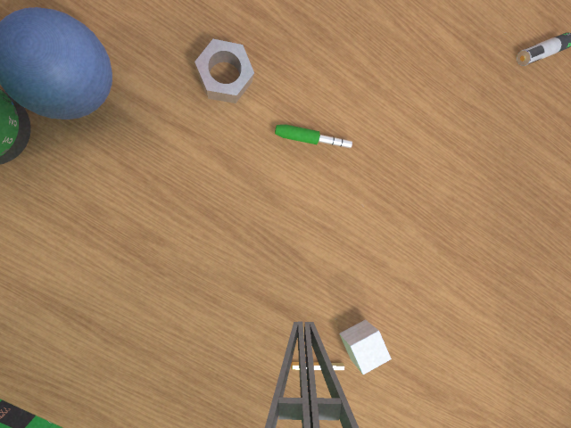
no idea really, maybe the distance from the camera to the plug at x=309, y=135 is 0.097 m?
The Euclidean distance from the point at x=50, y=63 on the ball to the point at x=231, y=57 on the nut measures 0.121 m.
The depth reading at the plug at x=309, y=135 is 0.272 m.
